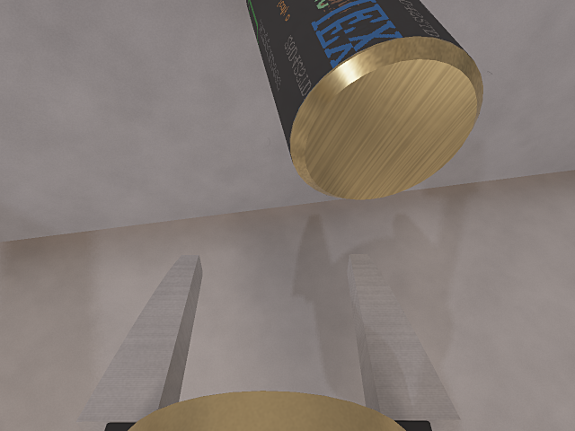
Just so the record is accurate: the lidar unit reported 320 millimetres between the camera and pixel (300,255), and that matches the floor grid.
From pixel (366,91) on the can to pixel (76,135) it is 188 millimetres.
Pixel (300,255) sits 320 millimetres from the camera.
